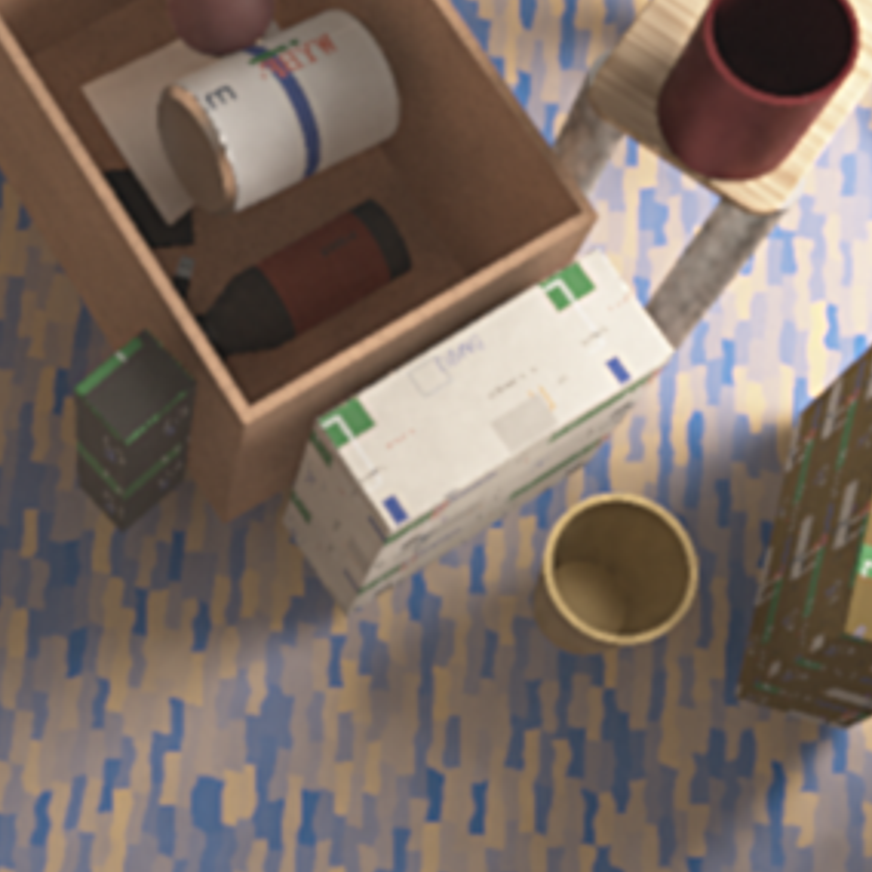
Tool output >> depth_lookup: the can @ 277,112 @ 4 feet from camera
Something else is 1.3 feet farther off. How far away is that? 5.3 feet.
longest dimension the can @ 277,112 0.4 feet.
